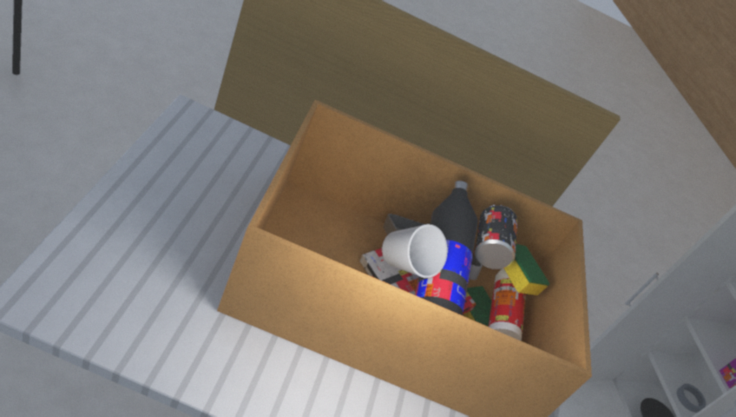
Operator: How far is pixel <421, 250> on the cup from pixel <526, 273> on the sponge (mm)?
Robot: 236 millimetres
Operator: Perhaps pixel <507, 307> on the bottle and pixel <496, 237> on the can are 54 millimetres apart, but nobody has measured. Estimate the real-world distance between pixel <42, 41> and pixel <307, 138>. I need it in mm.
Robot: 1904 millimetres
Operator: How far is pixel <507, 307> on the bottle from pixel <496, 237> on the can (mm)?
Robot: 160 millimetres
